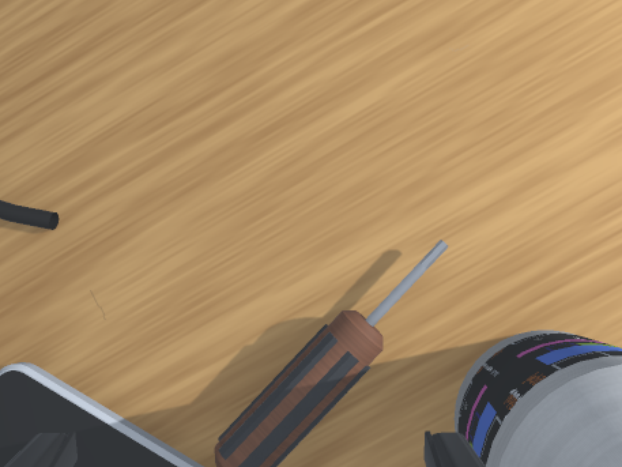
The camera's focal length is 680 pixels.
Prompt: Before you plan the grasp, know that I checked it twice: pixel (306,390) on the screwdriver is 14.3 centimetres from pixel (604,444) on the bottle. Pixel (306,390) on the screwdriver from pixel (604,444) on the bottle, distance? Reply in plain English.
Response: It comes to 14.3 centimetres.

